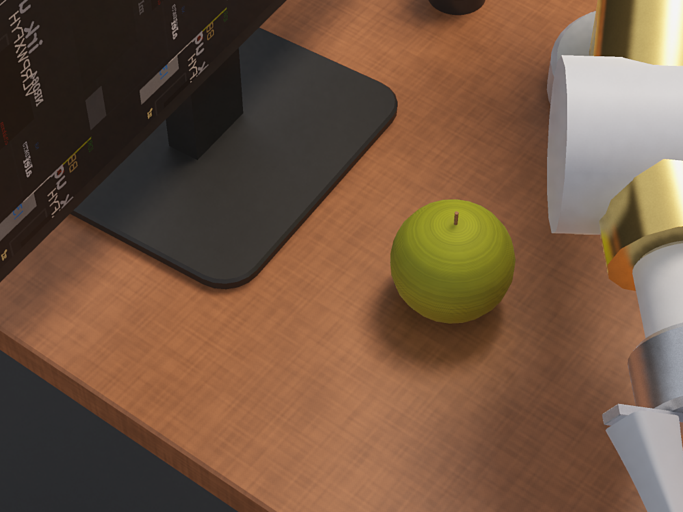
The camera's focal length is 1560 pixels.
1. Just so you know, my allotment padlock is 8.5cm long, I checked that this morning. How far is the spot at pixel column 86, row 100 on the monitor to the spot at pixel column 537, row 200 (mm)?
334 millimetres.
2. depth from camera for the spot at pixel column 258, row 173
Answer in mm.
1078 millimetres.
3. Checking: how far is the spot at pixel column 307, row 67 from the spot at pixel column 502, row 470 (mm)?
361 millimetres.
